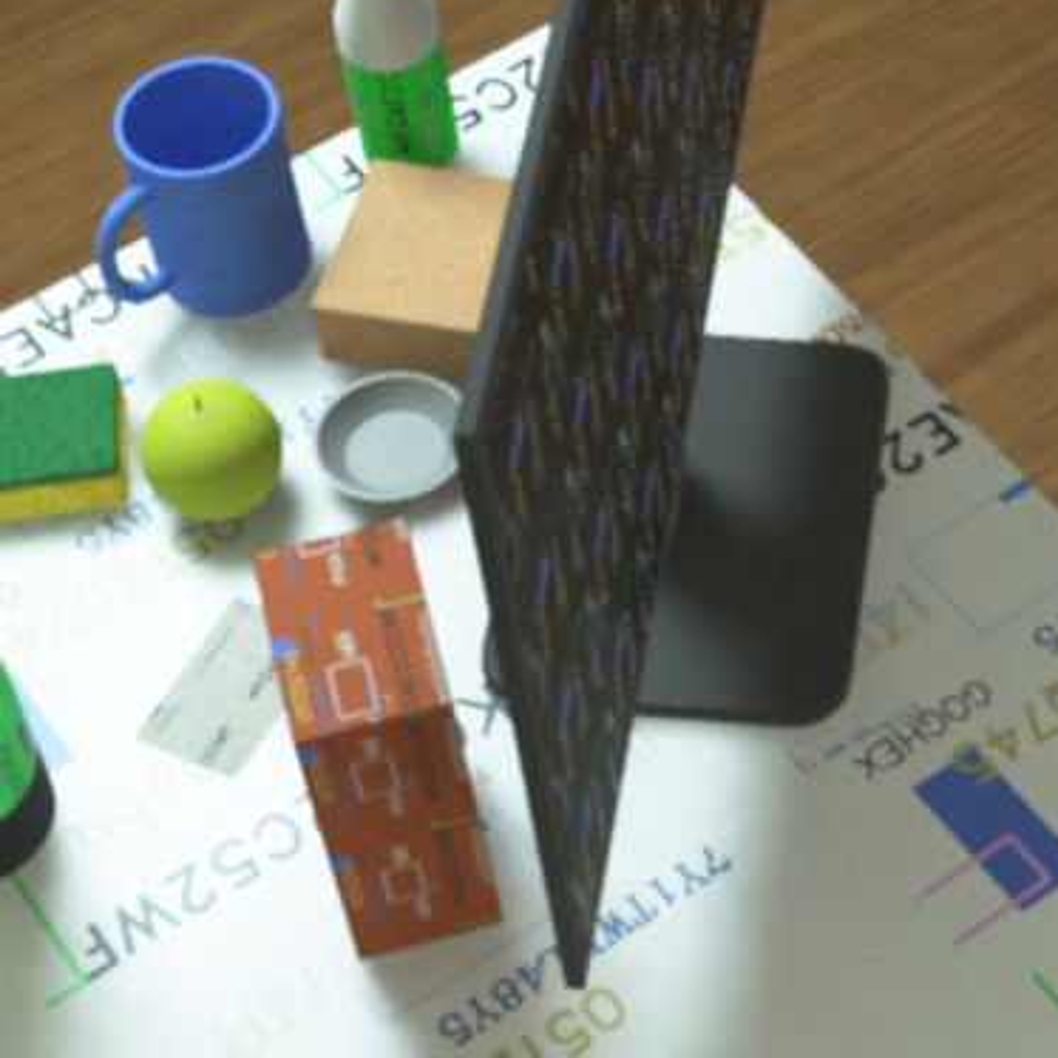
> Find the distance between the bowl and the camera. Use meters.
1.57 m
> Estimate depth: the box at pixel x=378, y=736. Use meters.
1.28 m
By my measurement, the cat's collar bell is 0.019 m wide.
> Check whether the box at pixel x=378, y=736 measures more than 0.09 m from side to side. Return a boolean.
false
